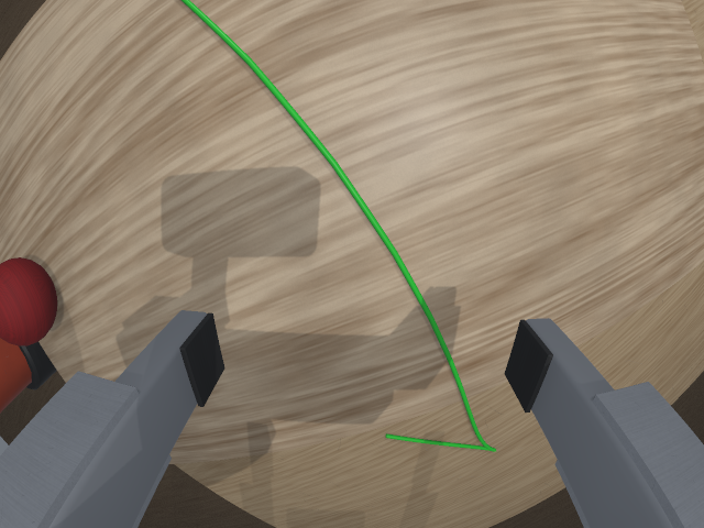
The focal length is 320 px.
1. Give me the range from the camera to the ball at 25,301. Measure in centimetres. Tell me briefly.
Somewhere near 13.6 centimeters.
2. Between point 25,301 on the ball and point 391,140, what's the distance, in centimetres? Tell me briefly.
About 25.5 centimeters.
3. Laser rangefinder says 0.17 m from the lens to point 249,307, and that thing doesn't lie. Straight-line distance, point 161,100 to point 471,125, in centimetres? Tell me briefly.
It comes to 15.8 centimeters.
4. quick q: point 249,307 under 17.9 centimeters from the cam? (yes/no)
Yes
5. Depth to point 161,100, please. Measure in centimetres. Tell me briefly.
The camera is 13.2 centimeters from point 161,100.
